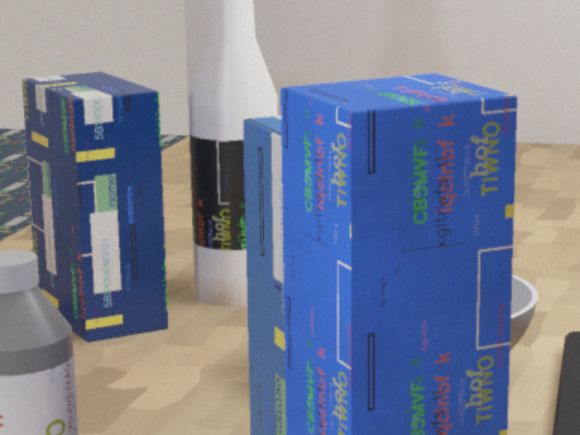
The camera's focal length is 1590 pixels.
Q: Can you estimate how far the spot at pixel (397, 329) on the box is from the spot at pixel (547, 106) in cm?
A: ~98.7 centimeters
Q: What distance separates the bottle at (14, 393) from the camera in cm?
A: ~73.9 centimeters
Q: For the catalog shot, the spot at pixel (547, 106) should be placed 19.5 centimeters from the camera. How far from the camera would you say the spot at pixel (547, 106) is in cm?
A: ~159.4 centimeters
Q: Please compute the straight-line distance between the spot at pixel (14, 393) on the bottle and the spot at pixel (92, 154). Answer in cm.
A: ~27.6 centimeters
